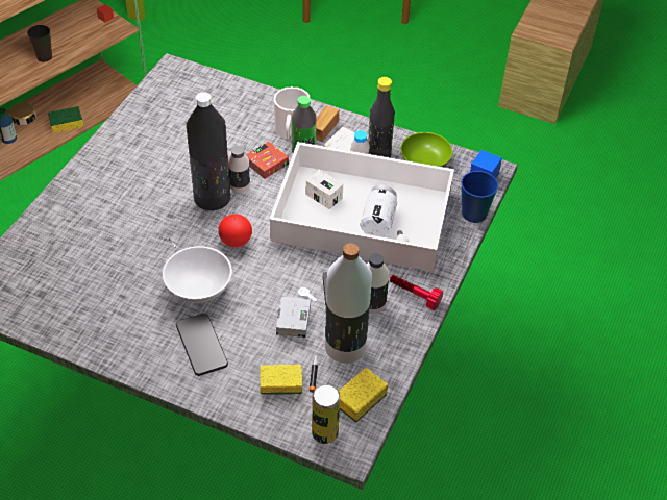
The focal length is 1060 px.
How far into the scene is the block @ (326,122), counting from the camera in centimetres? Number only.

265

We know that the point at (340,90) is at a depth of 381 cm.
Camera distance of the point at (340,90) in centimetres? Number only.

381

